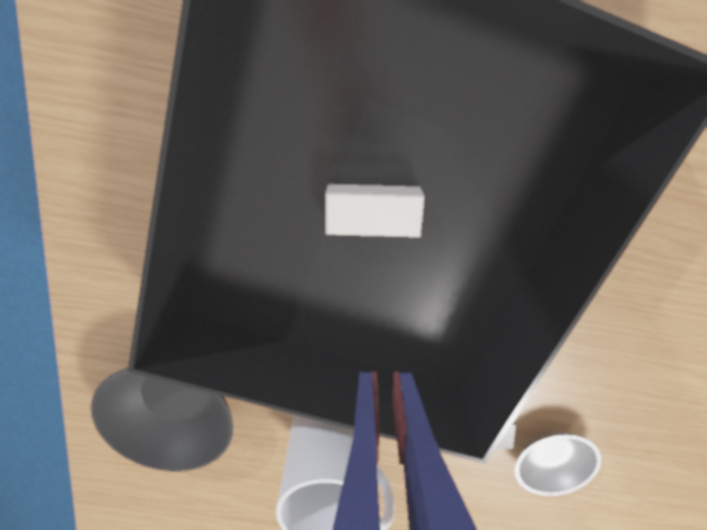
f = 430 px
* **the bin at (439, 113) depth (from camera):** 32.3 centimetres
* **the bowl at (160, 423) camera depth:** 44.9 centimetres
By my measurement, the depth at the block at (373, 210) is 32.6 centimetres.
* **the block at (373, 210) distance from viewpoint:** 32.6 centimetres
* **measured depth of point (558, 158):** 33.6 centimetres
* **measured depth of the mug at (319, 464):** 36.1 centimetres
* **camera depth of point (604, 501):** 50.5 centimetres
